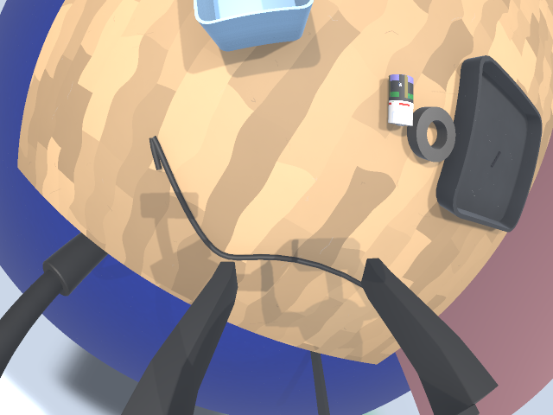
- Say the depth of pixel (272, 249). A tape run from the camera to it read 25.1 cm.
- 25.1 cm
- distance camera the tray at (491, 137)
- 19.1 cm
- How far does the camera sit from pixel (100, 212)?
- 23.3 cm
